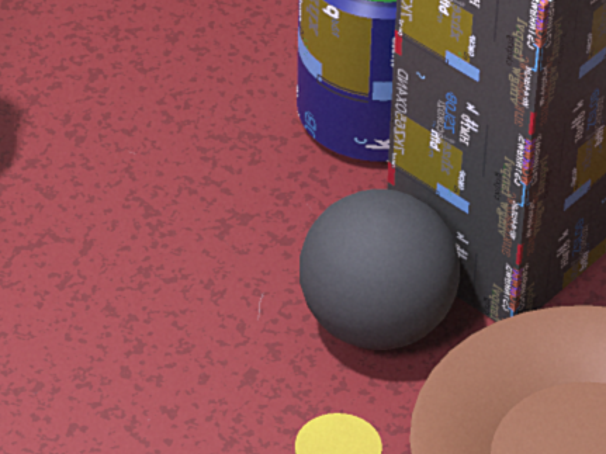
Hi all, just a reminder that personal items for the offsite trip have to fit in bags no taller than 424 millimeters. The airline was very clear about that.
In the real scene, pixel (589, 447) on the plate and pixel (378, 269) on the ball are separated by 112 millimeters, point to point.
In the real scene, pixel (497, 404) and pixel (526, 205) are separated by 83 millimeters, point to point.
